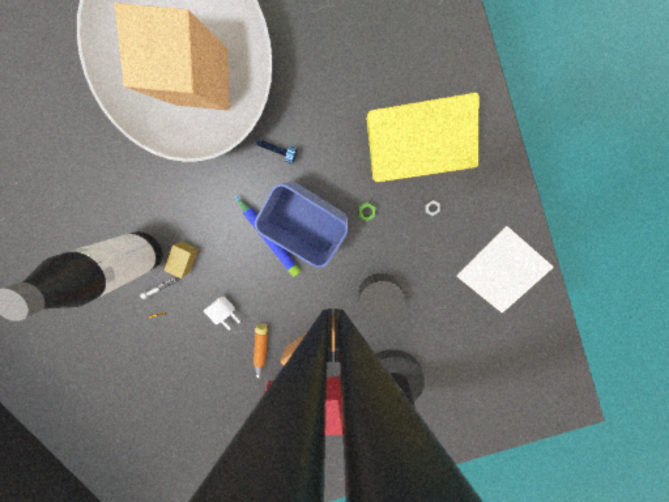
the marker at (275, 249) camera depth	346 mm
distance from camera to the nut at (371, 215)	331 mm
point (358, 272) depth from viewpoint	365 mm
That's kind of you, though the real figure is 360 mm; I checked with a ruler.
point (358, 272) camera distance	360 mm
